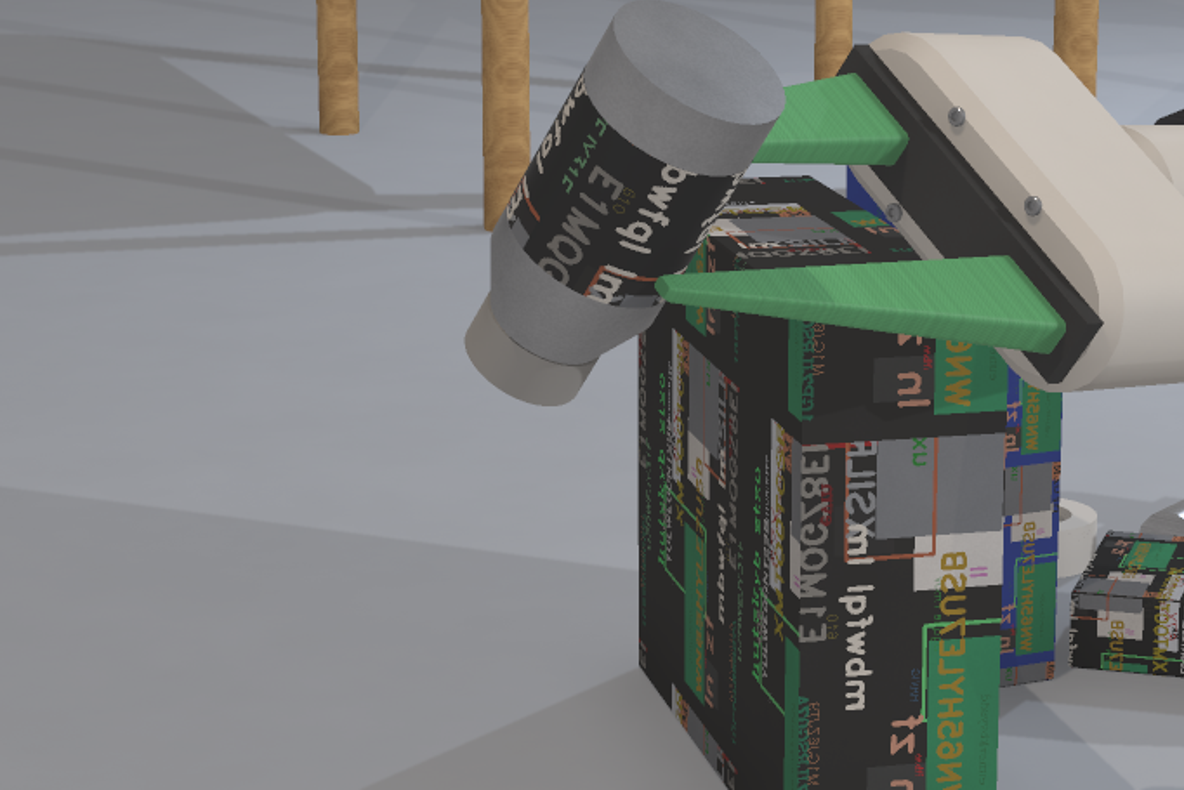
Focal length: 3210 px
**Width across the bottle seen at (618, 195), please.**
4.2 centimeters.

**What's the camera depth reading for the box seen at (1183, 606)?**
112 centimeters.

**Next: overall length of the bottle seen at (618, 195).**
9.9 centimeters.

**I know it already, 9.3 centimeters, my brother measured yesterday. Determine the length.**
9.3 centimeters.

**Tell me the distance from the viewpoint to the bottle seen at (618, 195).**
66.1 centimeters.

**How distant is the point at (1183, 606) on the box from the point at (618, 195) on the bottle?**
43.9 centimeters.

